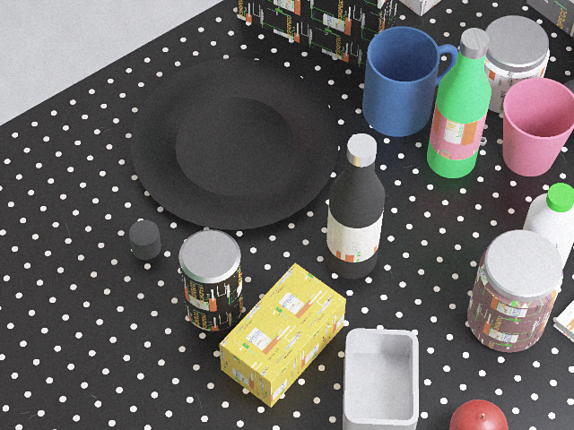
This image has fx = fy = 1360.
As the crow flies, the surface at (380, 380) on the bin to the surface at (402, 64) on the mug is 0.41 meters.
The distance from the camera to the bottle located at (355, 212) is 1.45 meters.
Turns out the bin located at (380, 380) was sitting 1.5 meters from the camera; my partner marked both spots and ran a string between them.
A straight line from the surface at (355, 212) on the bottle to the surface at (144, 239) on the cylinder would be 0.26 meters long.
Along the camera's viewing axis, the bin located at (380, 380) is 1.5 meters out.
